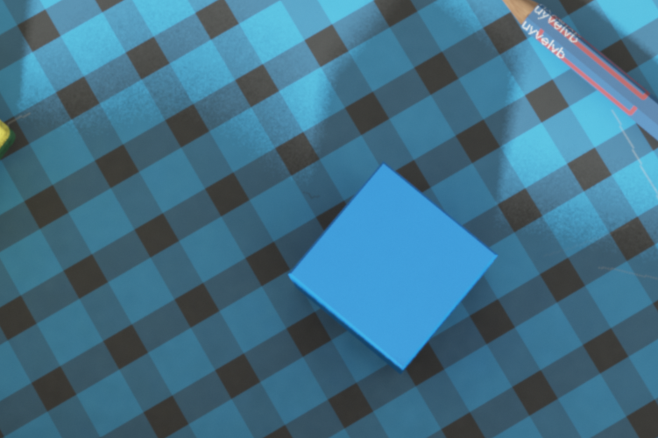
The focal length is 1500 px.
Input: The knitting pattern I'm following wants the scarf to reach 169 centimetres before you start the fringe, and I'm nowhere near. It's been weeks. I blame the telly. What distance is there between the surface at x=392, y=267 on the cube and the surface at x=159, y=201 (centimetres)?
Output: about 8 centimetres
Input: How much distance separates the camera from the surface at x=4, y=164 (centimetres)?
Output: about 45 centimetres
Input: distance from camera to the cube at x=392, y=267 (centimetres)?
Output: about 40 centimetres
